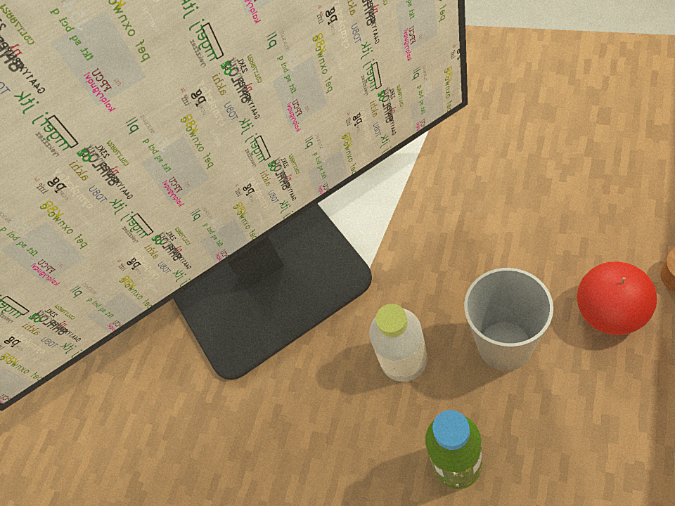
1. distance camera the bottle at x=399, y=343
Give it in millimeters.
approx. 636 mm
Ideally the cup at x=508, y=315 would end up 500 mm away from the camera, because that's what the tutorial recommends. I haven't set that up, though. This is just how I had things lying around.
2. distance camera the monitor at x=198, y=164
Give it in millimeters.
approx. 590 mm
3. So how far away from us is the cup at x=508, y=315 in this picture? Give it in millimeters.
approx. 706 mm
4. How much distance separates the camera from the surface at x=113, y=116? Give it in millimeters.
approx. 505 mm
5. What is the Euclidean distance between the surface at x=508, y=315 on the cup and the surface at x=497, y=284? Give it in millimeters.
approx. 64 mm
